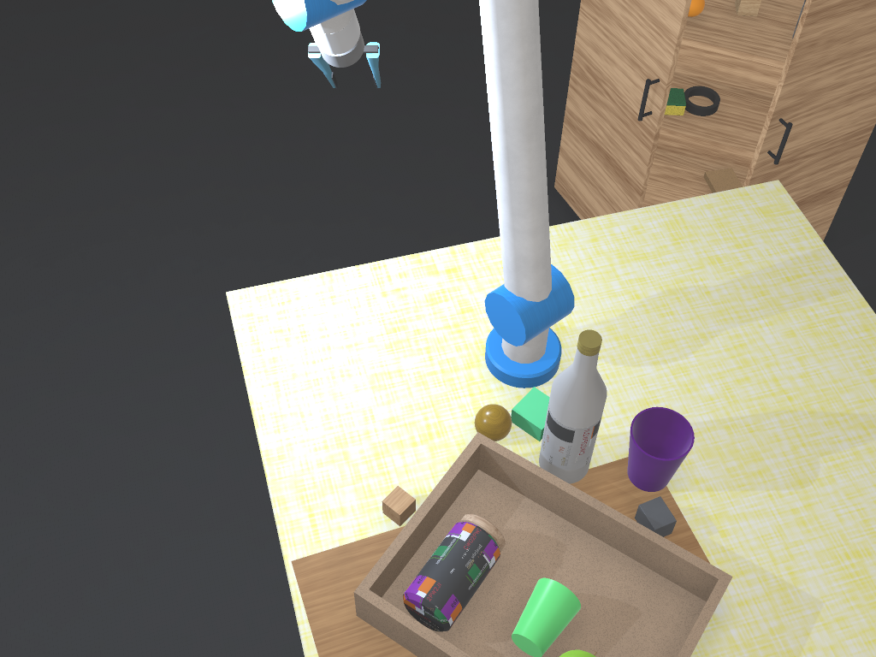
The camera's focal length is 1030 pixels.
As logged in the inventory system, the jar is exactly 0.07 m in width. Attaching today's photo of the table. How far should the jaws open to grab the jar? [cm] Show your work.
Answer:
Physical span = 7.0 cm (as stated)
So the width is 7.0 cm.
